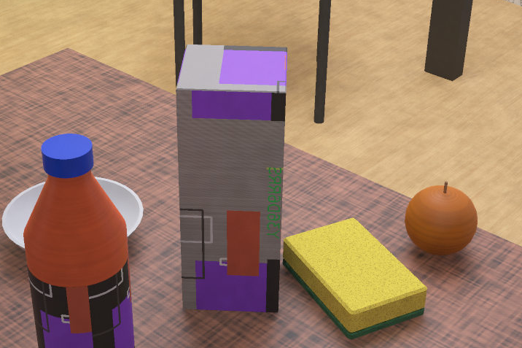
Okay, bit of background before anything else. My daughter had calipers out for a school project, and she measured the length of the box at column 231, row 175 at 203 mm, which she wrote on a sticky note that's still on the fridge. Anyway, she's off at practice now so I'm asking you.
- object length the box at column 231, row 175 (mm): 203
